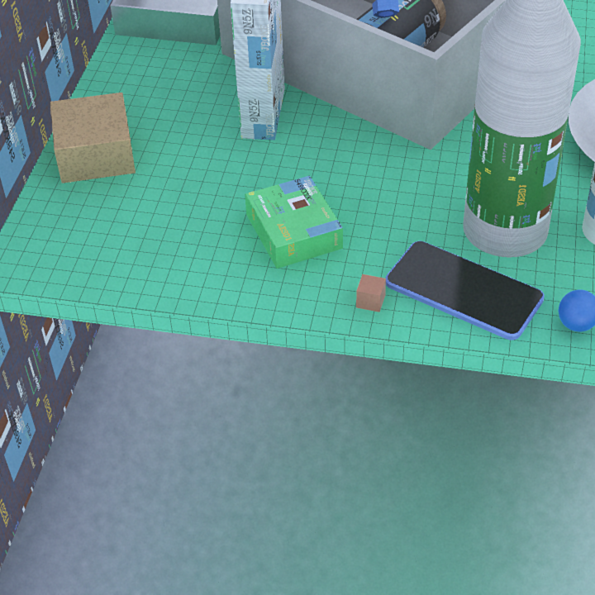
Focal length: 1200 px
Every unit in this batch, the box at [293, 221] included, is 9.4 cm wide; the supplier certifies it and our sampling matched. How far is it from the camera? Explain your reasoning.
Actual size ≈ 9.4 cm (given)
Opposite edges: (256, 232), (330, 210)
Apparent size = √((330 - 256)² + (232 - 210)²) = 77 px
Distance from the camera = focal length × actual size / apparent size = 1200 × 9.4 / 77 = 146.5 cm
